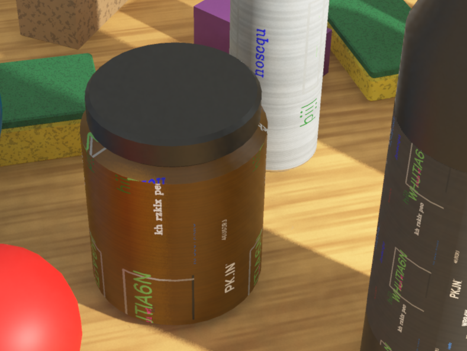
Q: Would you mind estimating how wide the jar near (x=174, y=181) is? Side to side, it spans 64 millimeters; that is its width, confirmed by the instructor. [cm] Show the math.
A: Actual size: about 6.4 cm (given)
Answer: 6.4 cm
